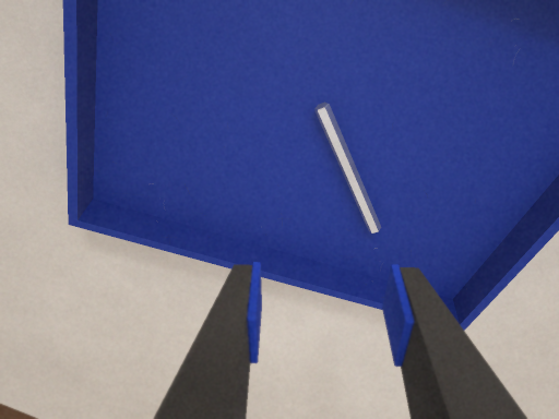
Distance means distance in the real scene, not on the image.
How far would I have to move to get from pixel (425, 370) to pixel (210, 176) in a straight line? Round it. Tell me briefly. The distance is about 0.14m.
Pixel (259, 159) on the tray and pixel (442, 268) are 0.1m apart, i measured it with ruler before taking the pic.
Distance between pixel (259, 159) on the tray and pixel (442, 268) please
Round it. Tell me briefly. It's 0.1m.
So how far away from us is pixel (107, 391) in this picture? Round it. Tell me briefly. That's 0.31m.
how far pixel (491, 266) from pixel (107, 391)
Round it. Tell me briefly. It comes to 0.27m.
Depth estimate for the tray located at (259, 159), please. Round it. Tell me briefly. That's 0.18m.
